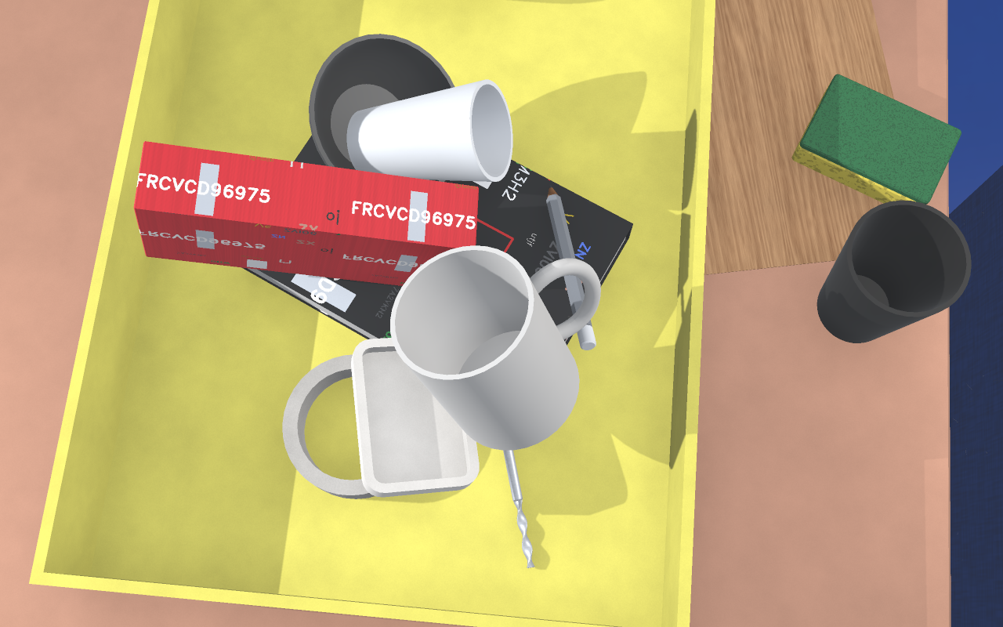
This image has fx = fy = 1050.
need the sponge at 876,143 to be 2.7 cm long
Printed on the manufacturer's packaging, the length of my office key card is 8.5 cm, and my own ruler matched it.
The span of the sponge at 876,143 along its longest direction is 9.9 cm.
